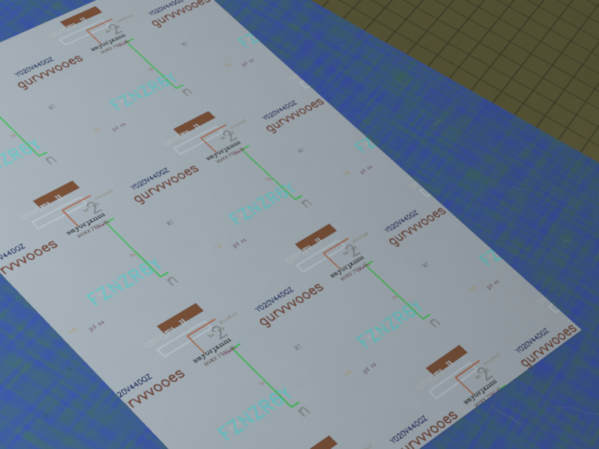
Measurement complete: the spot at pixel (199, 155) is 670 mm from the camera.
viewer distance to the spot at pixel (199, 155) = 670 mm
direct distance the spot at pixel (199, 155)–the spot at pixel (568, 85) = 1073 mm
